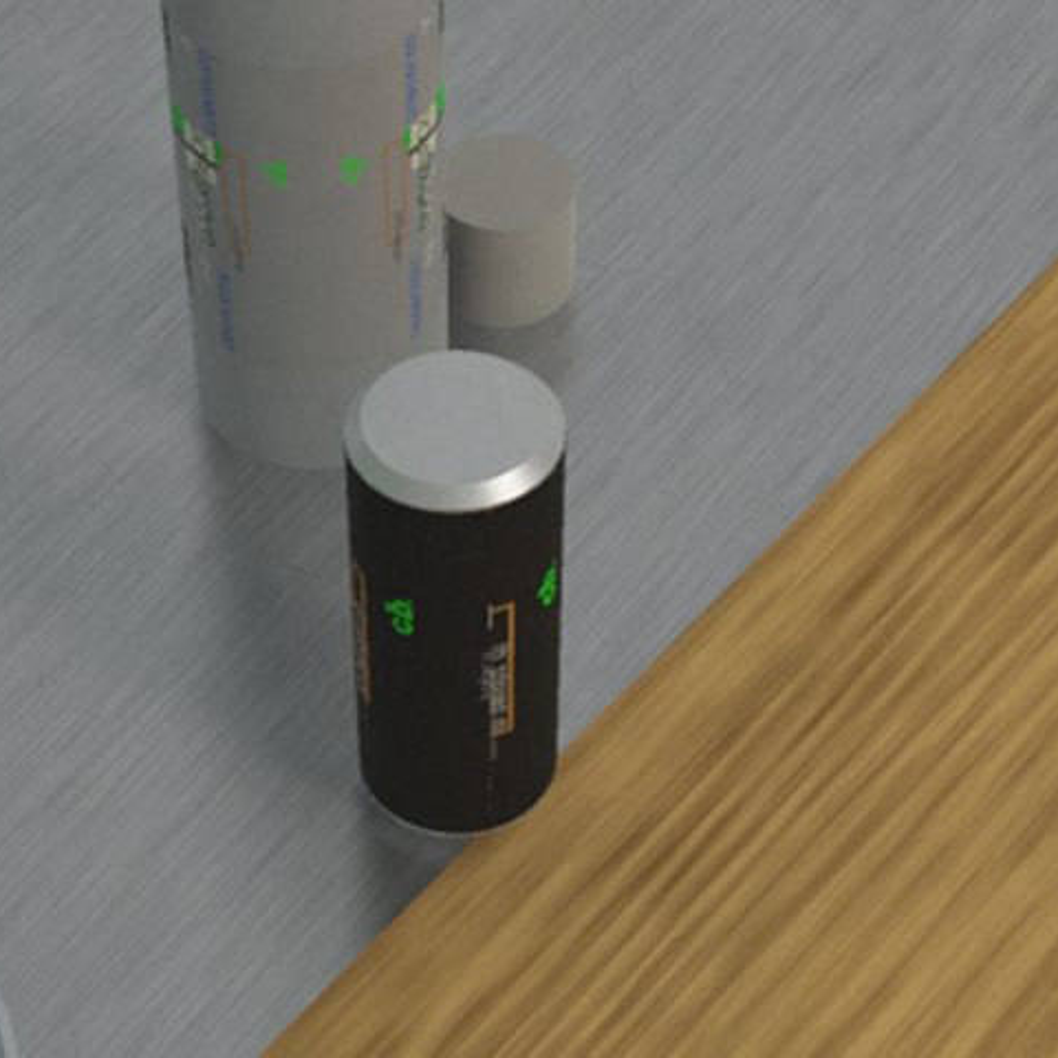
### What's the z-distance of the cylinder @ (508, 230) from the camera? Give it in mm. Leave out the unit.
939

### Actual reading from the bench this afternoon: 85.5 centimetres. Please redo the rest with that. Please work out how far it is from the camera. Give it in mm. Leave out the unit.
855

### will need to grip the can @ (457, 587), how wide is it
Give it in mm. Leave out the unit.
47

